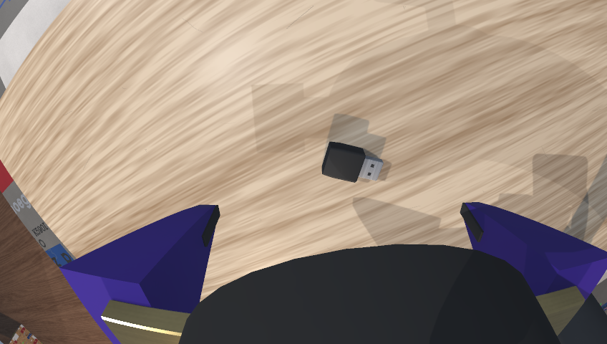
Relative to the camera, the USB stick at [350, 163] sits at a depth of 6.4 in.
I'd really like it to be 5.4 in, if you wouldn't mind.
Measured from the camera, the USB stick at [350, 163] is 6.4 in away.
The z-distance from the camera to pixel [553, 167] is 6.8 in.
